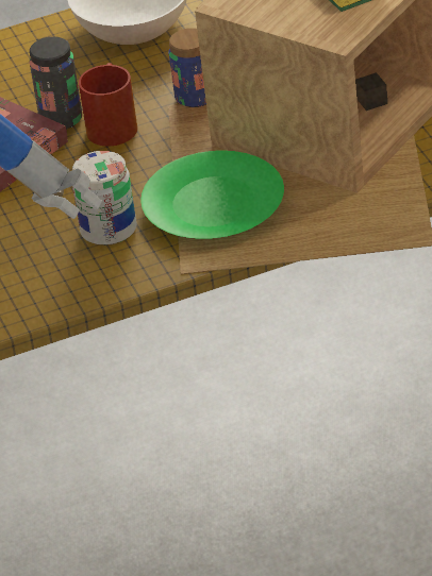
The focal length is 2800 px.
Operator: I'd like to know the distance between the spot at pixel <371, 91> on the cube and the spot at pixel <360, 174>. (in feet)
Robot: 0.5 feet
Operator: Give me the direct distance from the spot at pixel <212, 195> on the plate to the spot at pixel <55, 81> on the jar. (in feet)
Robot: 0.9 feet
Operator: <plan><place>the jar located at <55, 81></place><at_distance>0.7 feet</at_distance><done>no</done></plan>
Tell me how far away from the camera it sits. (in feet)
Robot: 12.8 feet
